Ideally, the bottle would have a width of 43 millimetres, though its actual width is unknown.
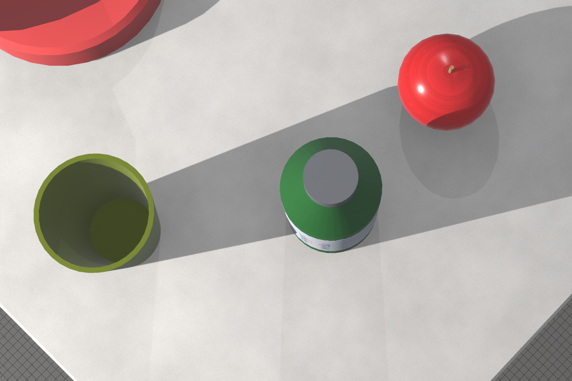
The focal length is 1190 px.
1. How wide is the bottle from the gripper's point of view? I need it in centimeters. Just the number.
5.8
